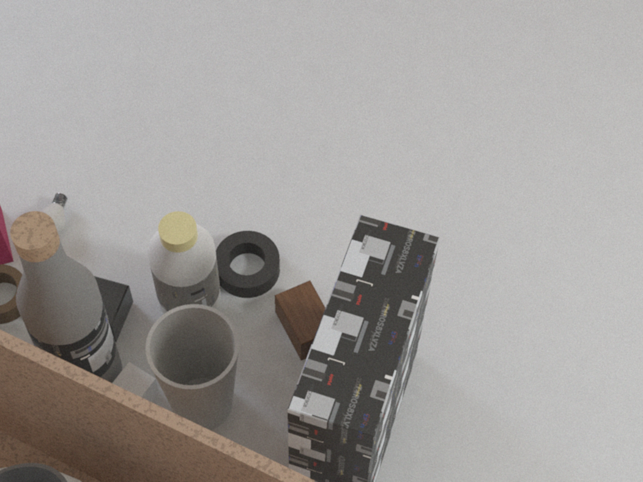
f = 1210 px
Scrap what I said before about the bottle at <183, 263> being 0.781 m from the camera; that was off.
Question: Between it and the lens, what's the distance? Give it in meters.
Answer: approx. 0.945 m

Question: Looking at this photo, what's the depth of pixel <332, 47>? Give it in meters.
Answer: approx. 1.174 m

